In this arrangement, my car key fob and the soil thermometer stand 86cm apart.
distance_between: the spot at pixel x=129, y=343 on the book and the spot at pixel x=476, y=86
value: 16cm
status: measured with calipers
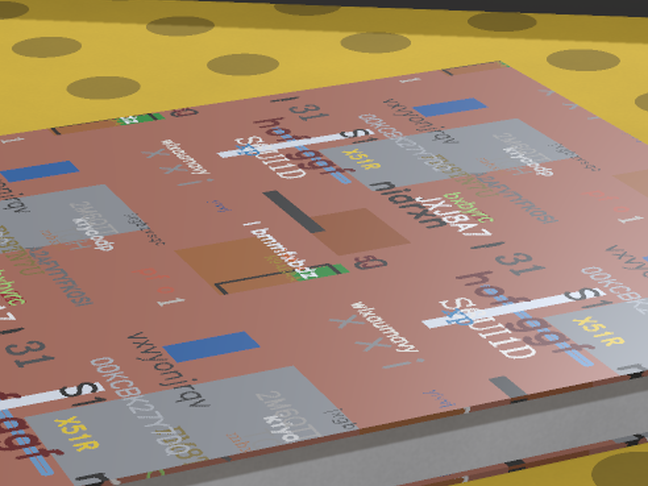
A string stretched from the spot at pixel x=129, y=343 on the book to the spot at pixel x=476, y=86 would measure 16cm.
